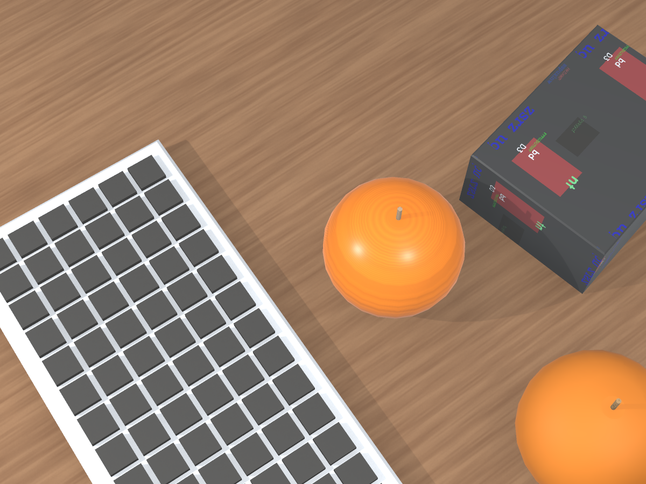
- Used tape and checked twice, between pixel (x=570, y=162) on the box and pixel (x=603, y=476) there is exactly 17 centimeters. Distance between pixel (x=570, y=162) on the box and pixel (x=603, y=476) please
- Straight line: 17 centimeters.
